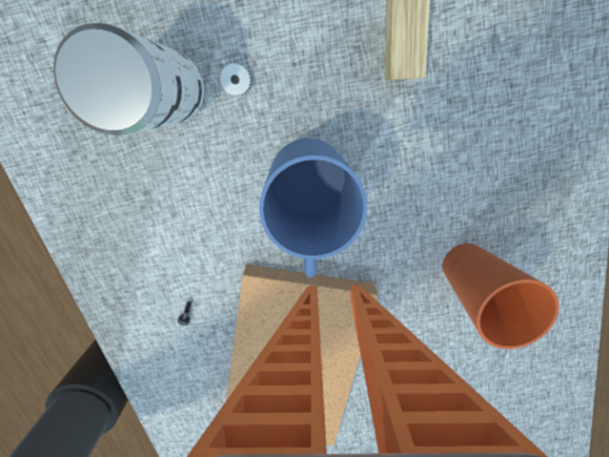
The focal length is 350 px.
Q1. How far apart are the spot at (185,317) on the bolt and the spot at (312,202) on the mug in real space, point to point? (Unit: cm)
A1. Around 20.3cm.

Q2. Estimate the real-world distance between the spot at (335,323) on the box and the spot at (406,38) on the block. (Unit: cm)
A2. Just about 29.6cm.

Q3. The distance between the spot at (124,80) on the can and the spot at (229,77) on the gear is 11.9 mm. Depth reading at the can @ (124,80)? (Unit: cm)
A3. Estimated at 21.6cm.

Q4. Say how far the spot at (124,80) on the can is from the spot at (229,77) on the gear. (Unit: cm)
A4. That 11.9 mm doesn't fit this picture. I'd estimate 11.9cm.

